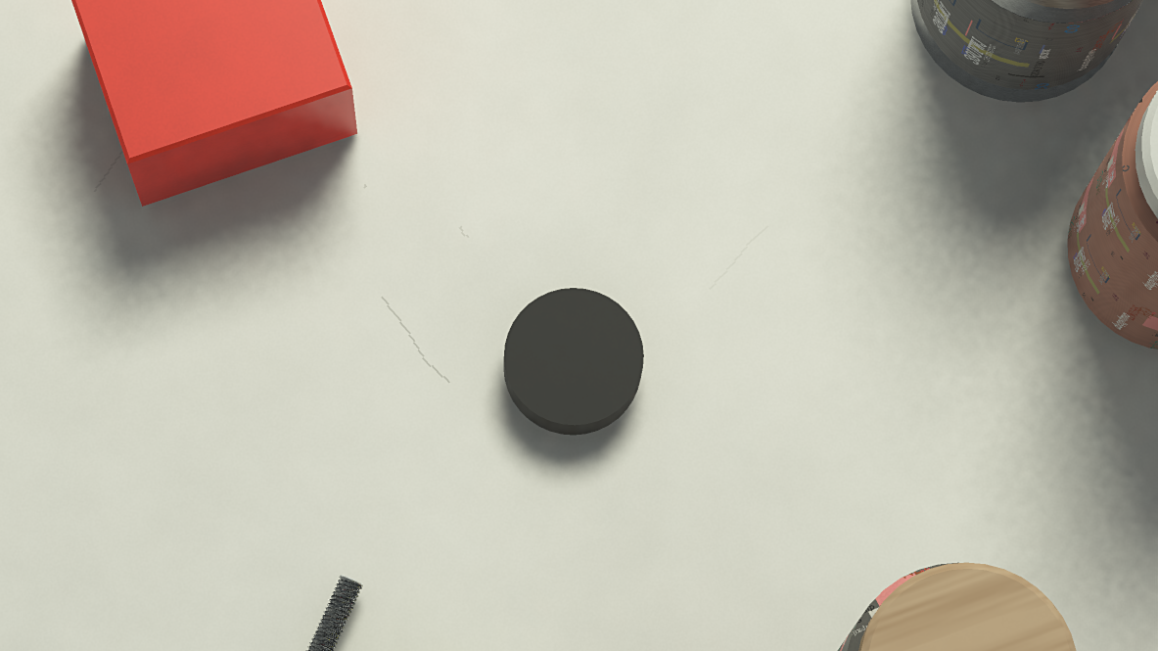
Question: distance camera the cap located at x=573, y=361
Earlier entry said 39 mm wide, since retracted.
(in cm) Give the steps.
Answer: Actual span: about 4.1 cm
Endpoints: (504, 357), (642, 365)
Span in pixels = sqrt((642 - 504)^2 + (365 - 357)^2) = 138 px
Focal length: about 4020 px
Depth = focal length * actual span / span in pixels = 4020 * 4.1 / 138 = 119.4 cm
